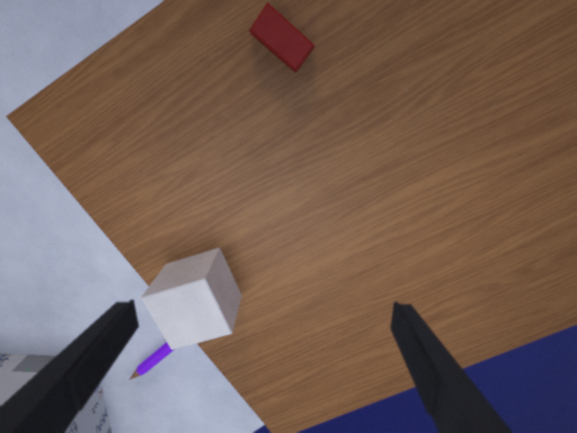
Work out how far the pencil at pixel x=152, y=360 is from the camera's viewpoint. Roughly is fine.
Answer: About 27 centimeters.
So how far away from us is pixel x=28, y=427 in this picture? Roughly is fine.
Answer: About 7 centimeters.
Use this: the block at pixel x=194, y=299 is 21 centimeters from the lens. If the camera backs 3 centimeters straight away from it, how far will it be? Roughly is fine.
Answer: 24 centimeters.
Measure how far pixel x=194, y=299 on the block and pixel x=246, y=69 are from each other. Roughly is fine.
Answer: About 15 centimeters.
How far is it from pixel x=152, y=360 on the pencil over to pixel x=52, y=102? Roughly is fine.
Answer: About 22 centimeters.
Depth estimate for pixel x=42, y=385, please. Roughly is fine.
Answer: About 8 centimeters.
